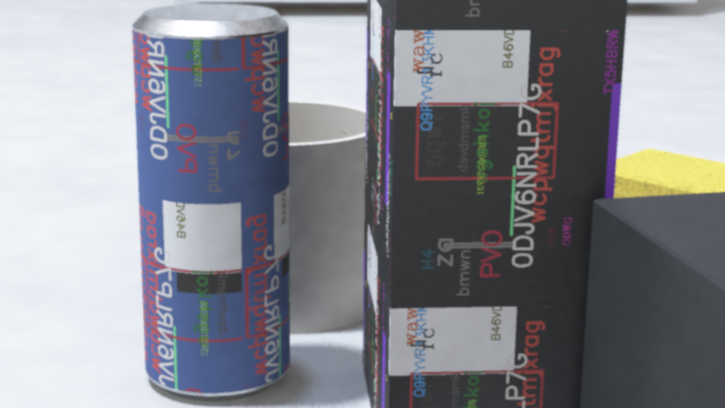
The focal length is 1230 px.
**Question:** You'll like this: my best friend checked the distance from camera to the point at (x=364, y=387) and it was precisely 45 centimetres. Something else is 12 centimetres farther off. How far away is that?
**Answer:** 57 centimetres

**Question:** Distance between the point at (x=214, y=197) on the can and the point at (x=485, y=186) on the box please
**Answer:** approx. 10.6 centimetres

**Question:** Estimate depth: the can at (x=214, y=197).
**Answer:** approx. 41.2 centimetres

